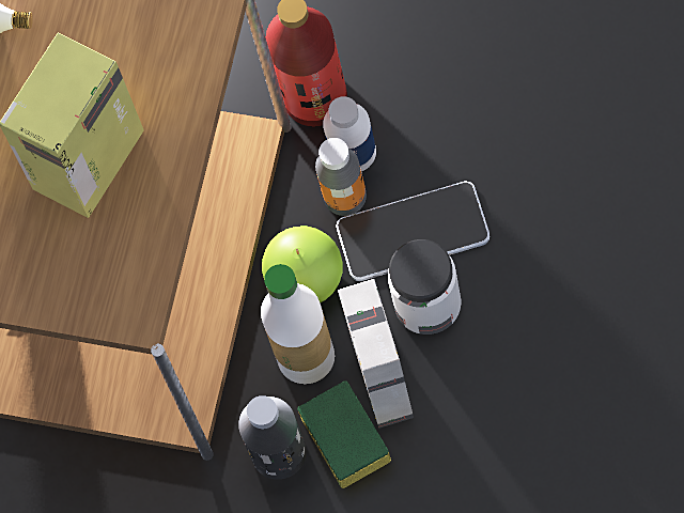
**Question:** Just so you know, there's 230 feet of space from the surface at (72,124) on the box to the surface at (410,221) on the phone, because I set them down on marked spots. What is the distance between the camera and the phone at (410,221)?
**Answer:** That's 10.3 feet.

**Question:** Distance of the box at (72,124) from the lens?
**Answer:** 8.8 feet.

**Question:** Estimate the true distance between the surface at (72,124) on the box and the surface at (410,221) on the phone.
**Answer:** Roughly 1.8 feet. The 230 feet figure must have the wrong number or unit.

